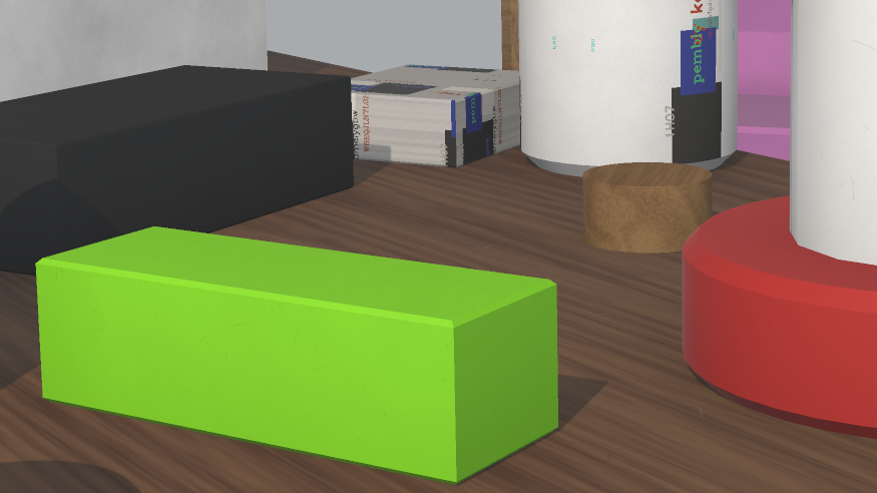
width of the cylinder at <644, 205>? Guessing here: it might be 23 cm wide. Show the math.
Distance ≈ 66.0 cm
Opposite edges: (583, 207), (712, 207)
Size in pixels = 712 − 583 = 129 px
Focal length ≈ 1990 px
Physical size = distance × size in pixels ÷ focal length = 66.0 × 129 ÷ 1990 = 4.3 cm
